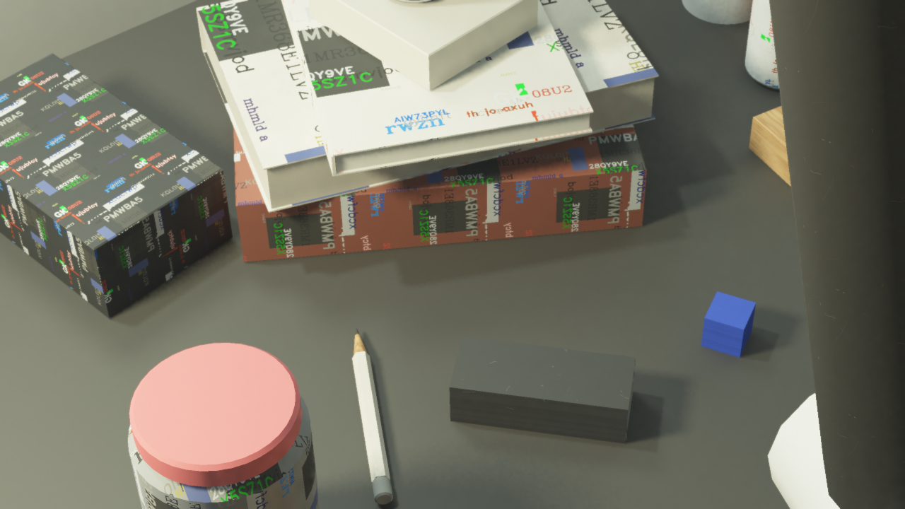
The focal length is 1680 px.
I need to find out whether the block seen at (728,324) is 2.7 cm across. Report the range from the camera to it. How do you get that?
Physical size ≈ 2.7 cm
Edge pixels: (705, 317), (750, 331)
Size in the image = √((750 − 705)² + (331 − 317)²) = 47 px
Distance = focal length × physical size ÷ size in the image = 1680 × 2.7 ÷ 47 = 96.5 cm
